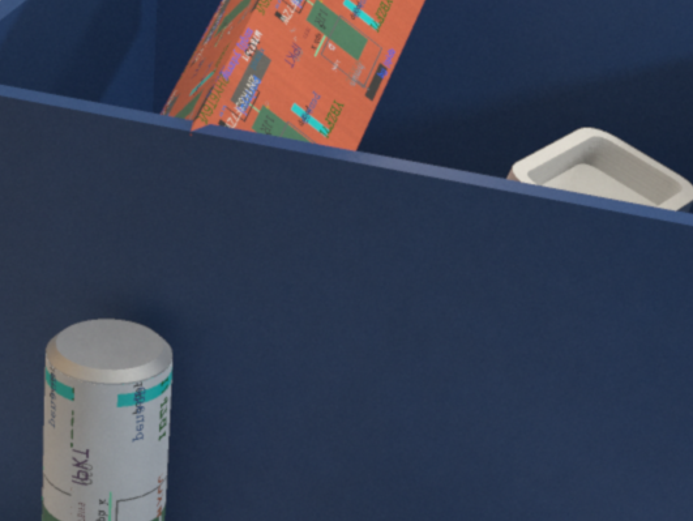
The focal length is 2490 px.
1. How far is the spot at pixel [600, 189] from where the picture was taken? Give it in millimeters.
1156
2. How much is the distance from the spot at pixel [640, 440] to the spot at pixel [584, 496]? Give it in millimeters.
37
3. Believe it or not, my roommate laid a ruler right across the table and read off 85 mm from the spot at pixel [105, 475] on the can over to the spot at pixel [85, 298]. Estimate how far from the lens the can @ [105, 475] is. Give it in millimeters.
1032
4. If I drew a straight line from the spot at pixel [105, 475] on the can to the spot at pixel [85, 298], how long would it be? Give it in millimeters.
85
